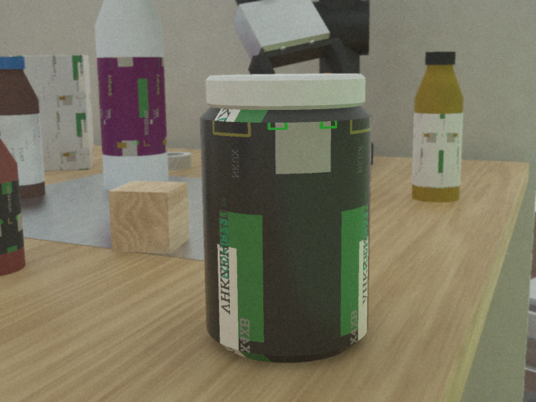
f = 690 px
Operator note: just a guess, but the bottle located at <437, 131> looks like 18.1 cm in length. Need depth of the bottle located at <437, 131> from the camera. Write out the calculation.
Real size ≈ 15.1 cm
Edge pixels: (435, 202), (440, 52)
Size in pixels = sqrt((440 - 435)^2 + (202 - 52)^2) = 150 px
Depth = focal length * real size / size in pixels = 690 * 15.1 / 150 = 69.5 cm
